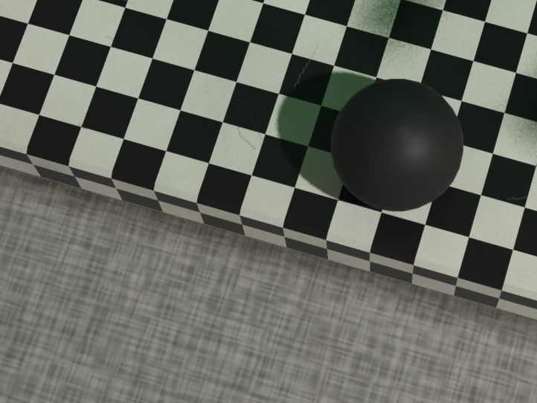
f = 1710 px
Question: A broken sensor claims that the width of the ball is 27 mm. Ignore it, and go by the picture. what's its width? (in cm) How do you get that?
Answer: Depth ≈ 51.3 cm
Opposite edges: (331, 144), (462, 144)
Apparent size = 462 − 331 = 131 px
Actual size = depth × apparent size / focal length = 51.3 × 131 / 1710 = 3.9 cm
